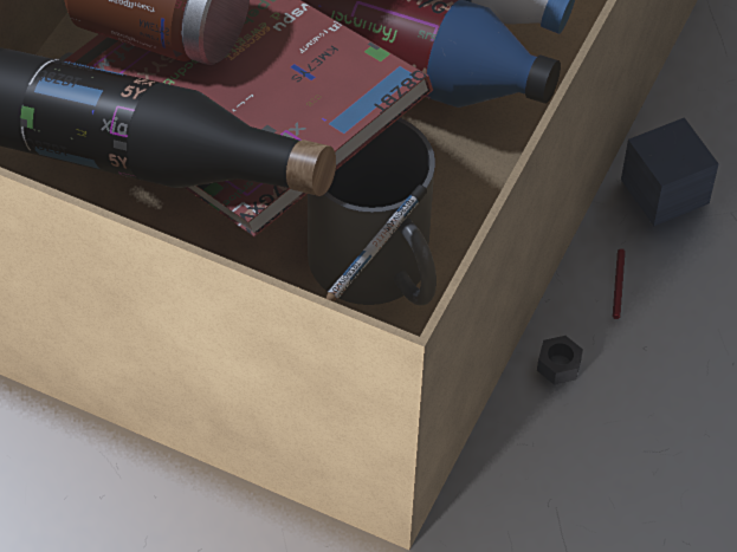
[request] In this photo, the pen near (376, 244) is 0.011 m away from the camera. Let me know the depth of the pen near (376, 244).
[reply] That 0.011 m doesn't fit this picture. I'd estimate 1.32 m.
